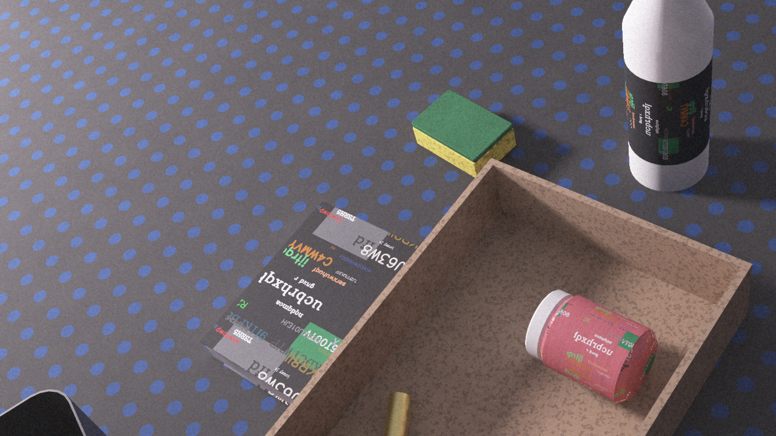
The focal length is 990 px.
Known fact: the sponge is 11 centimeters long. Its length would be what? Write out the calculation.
Actual size ~ 11.0 cm, as given
No estimate is needed, so the answer is 11.0 cm.
